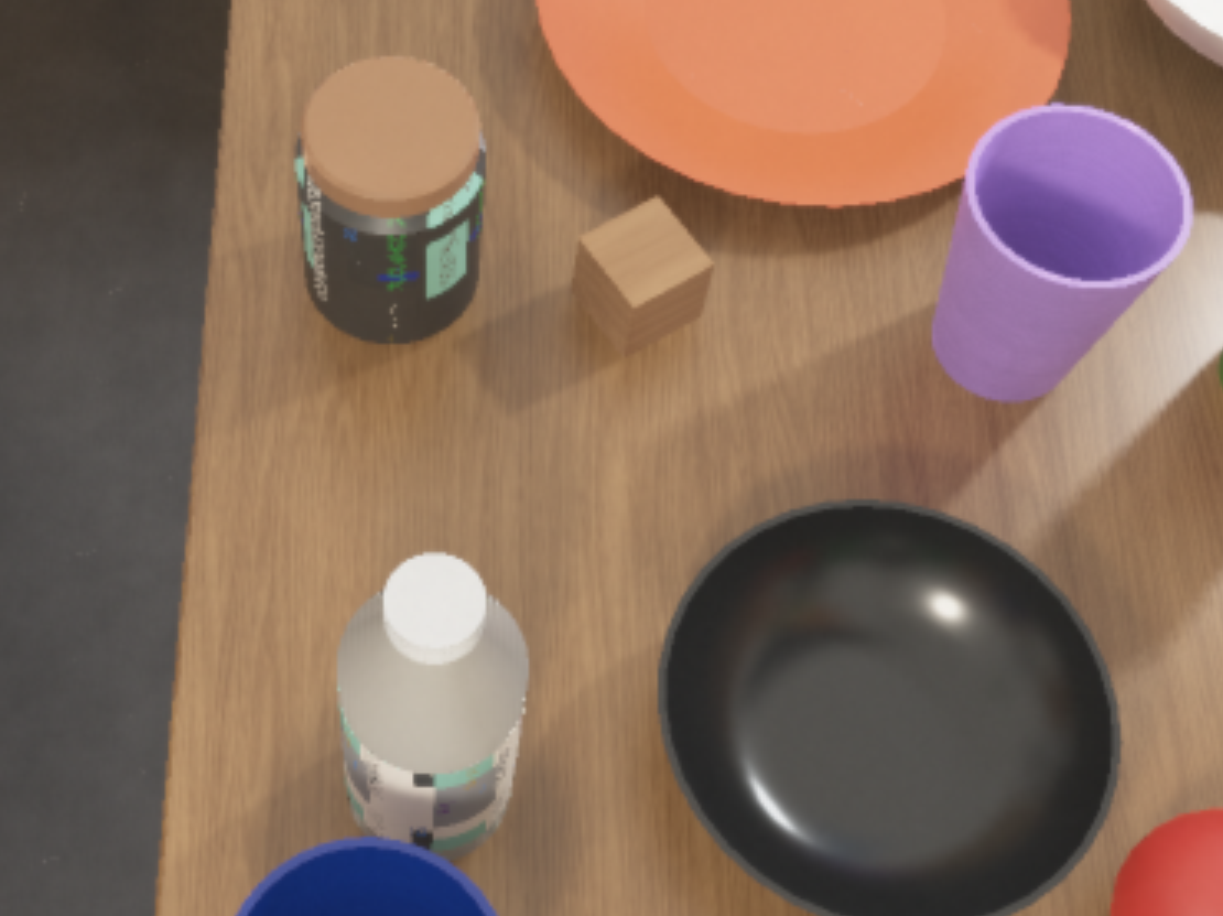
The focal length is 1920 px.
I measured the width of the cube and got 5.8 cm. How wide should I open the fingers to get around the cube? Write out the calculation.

Physical span ≈ 5.8 cm (your figure)
No estimate is needed, so the answer is 5.8 cm.
